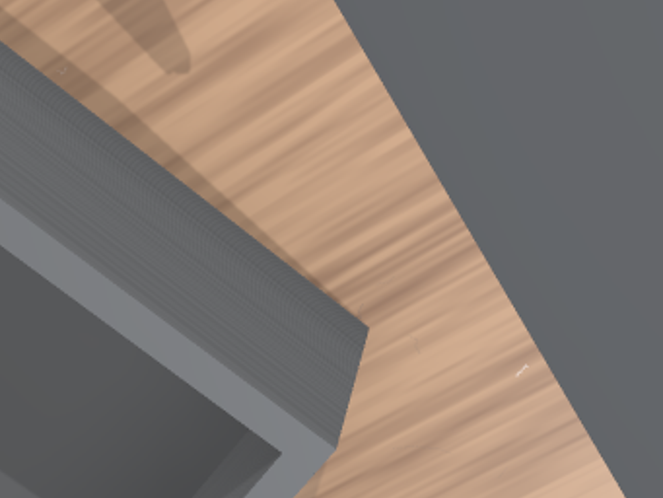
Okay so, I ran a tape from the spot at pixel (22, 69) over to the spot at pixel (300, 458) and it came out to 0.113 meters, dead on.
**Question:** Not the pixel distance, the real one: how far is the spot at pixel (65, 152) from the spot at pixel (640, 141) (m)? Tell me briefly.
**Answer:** Straight line: 0.126 meters.

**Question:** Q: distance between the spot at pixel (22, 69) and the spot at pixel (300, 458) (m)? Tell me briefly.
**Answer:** I'll go with the given 0.113 meters.

